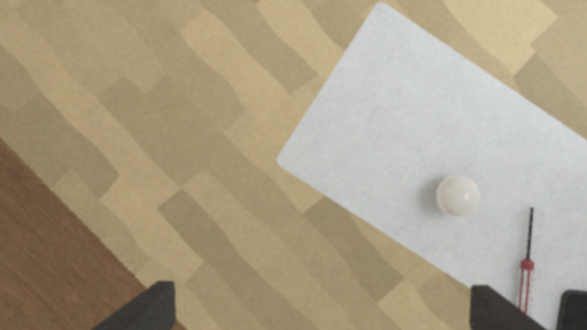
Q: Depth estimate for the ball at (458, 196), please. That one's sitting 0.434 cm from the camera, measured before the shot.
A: 0.434 cm can't be right. It looks like about 0.434 m.
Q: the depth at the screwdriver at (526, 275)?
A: 0.468 m
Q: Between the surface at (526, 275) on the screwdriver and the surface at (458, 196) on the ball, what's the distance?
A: 0.13 m
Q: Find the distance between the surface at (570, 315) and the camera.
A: 0.476 m
